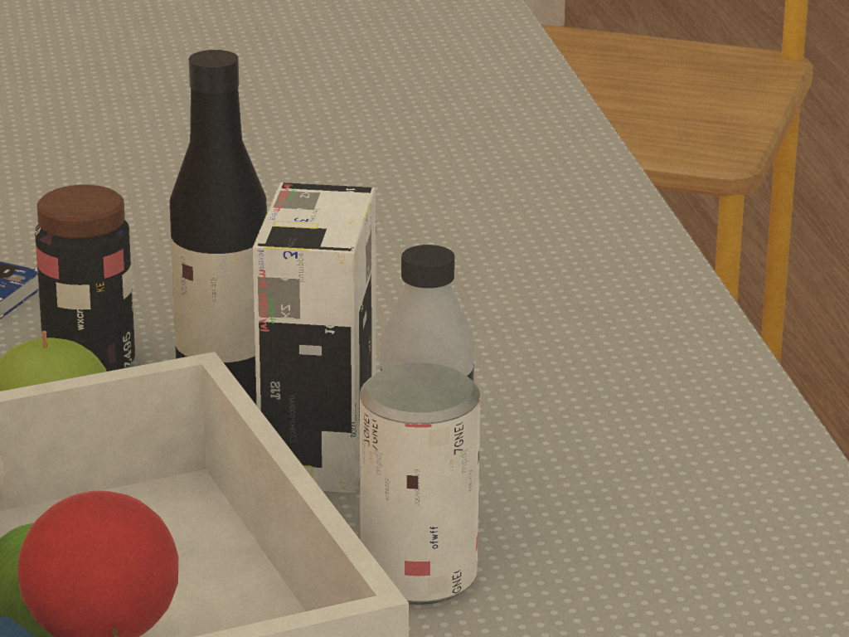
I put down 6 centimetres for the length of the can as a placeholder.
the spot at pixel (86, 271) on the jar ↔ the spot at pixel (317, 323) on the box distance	21 centimetres
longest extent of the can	13 centimetres
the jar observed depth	165 centimetres
